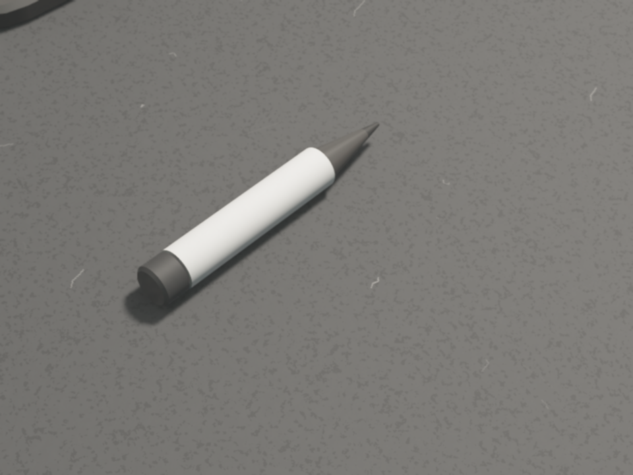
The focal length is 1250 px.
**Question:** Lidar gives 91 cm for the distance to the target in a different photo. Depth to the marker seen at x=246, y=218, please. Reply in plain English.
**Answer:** The marker seen at x=246, y=218 is at a depth of 36.5 cm.

